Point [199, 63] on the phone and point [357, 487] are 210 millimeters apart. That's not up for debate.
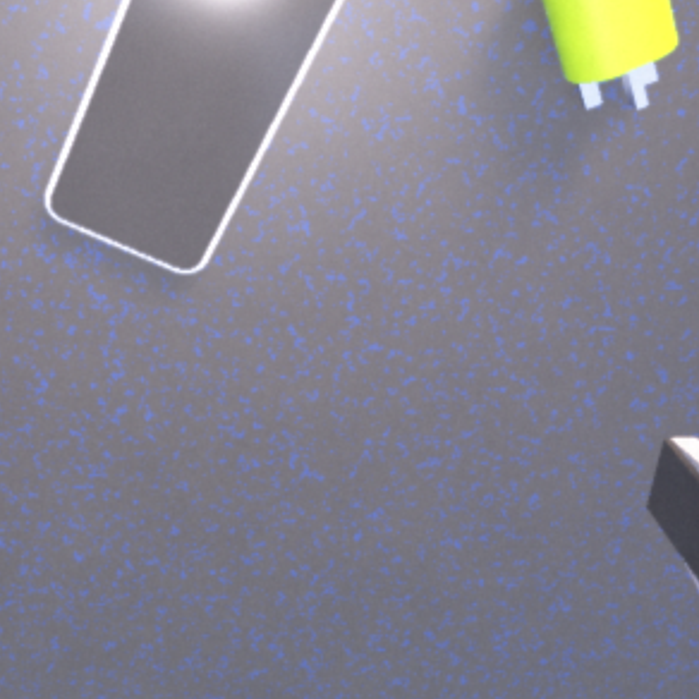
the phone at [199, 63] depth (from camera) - 274 millimeters
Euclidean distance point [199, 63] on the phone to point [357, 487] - 210 millimeters
